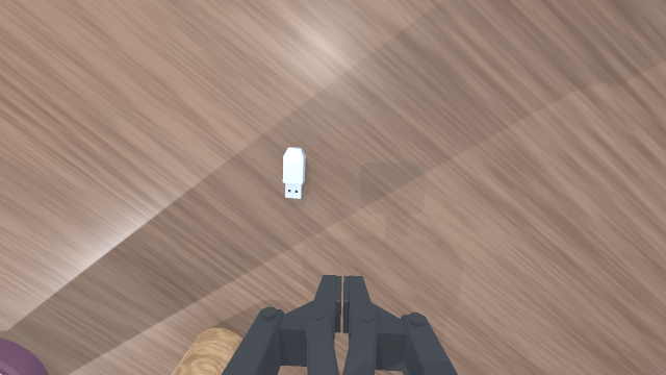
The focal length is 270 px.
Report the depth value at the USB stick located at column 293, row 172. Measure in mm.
197 mm

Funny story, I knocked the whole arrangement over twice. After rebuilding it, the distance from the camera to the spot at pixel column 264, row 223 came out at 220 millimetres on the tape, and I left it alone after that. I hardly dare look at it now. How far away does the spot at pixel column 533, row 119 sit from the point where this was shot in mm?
185 mm

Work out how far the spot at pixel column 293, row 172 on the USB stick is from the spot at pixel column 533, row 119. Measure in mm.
169 mm

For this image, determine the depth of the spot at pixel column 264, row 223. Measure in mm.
220 mm

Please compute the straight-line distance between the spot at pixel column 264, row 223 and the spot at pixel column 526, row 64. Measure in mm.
216 mm

